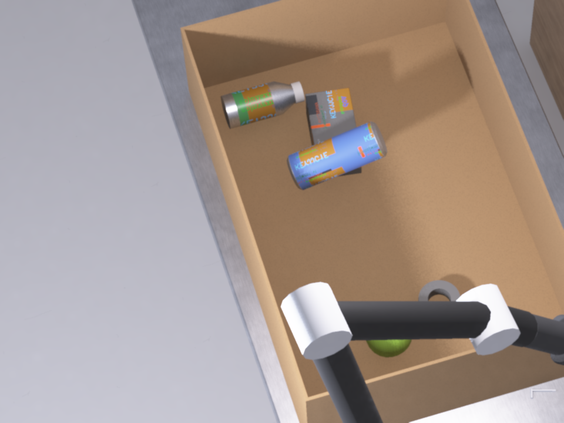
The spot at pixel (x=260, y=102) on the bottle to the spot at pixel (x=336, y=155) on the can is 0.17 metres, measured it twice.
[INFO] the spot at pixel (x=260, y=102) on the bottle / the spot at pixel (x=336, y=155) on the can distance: 0.17 metres
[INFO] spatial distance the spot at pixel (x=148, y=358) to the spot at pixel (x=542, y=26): 0.9 metres
